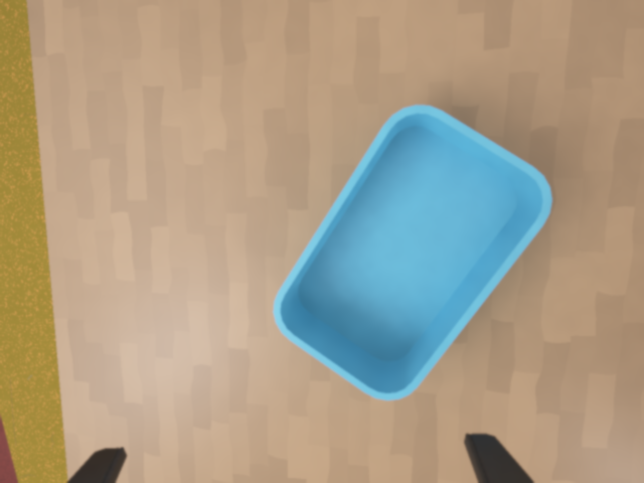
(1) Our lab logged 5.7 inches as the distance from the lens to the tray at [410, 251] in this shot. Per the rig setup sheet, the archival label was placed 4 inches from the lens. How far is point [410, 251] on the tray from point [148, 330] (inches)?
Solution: 4.6 inches
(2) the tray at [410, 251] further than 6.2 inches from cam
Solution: No
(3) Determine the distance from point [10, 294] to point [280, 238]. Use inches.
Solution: 5.3 inches
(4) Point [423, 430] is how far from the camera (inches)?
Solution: 6.1 inches
